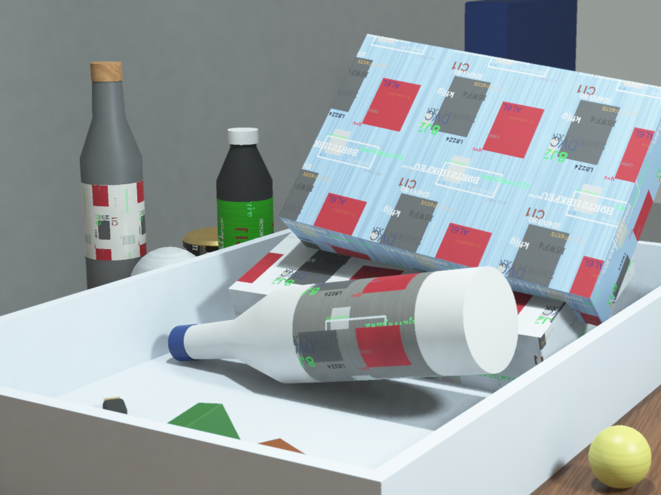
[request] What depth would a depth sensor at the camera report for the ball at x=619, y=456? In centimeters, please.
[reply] 79.9
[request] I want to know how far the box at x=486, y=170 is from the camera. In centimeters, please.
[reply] 103.1
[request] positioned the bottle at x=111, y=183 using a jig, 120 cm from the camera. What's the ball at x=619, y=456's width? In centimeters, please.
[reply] 3.8
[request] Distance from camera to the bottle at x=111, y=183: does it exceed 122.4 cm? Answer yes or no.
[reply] No
